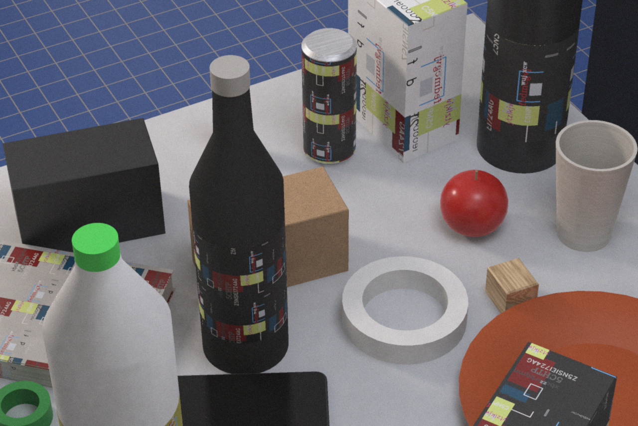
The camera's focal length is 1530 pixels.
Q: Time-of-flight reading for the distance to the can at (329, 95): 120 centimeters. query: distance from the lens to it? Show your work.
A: Depth = 120.0 cm (your figure)
So the depth is 120.0 cm.
